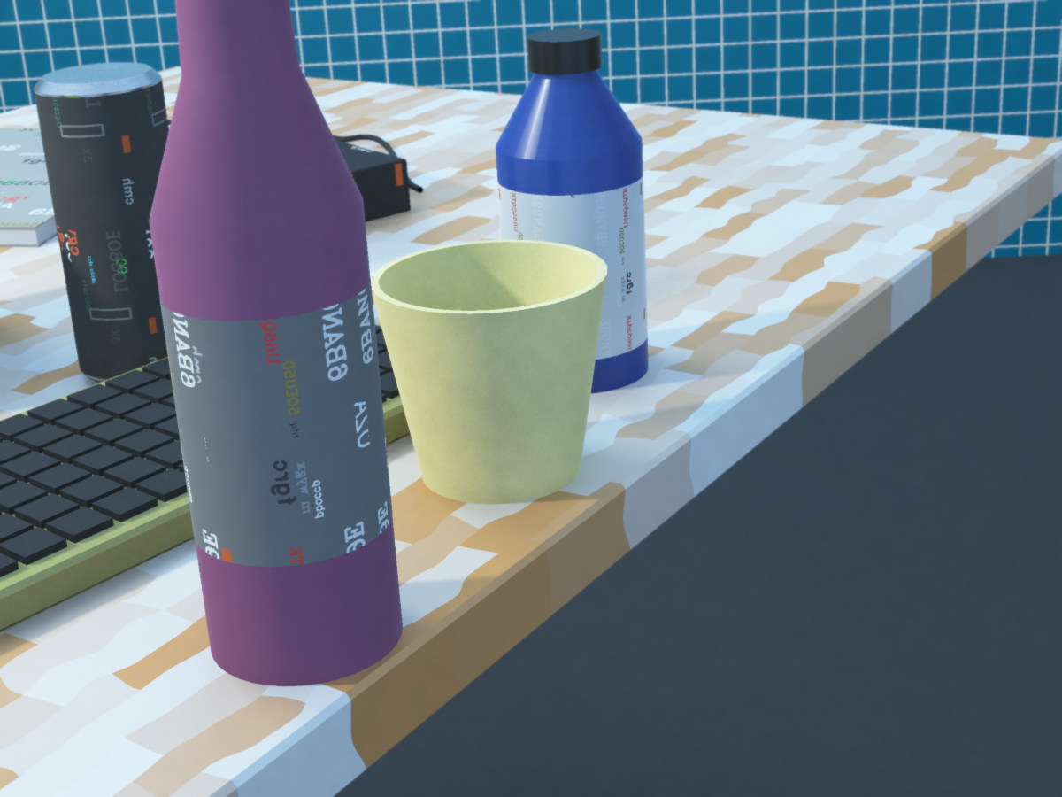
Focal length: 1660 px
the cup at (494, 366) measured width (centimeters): 7.1
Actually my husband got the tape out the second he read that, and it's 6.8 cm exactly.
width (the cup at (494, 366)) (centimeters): 6.8
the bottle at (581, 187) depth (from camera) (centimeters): 62.9
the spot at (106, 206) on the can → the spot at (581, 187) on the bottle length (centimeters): 19.1
